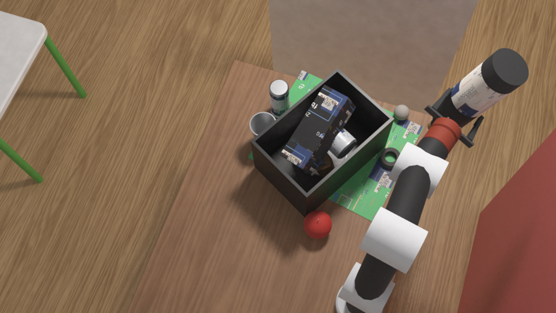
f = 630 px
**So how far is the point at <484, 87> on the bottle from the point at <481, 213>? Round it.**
1 metre

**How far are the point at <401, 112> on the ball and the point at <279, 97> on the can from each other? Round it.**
0.3 metres

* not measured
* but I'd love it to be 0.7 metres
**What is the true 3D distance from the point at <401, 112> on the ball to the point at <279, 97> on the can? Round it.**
0.3 metres

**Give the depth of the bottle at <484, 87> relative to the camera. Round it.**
1.3 metres

